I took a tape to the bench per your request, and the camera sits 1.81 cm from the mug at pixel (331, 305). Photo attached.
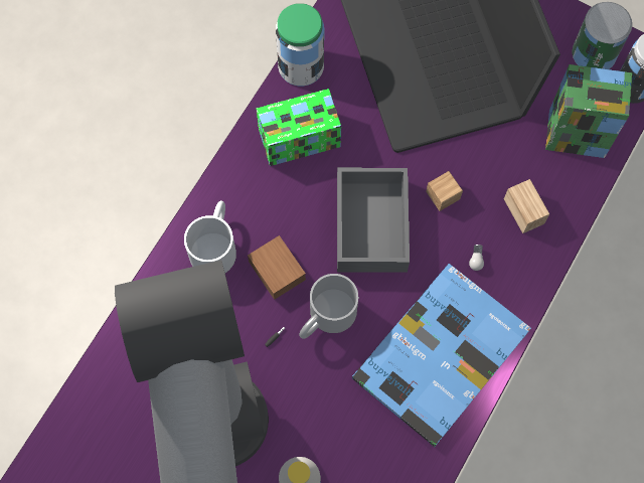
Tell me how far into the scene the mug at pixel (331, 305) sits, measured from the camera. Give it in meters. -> It looks closer to 1.81 m, so I'd double-check that 1.81 cm.
